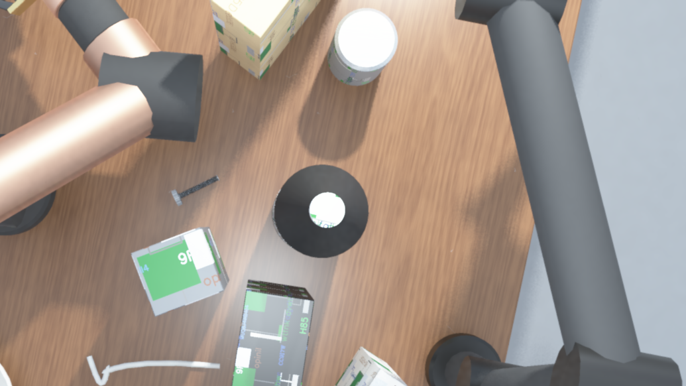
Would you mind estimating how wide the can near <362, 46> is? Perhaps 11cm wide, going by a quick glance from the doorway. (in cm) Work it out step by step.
Distance ≈ 109.5 cm
Edges: (333, 35), (390, 58)
Size in pixels = √((390 − 333)² + (58 − 35)²) = 61 px
Focal length ≈ 1050 px
Physical size = distance × size in pixels / focal length = 109.5 × 61 / 1050 = 6.4 cm
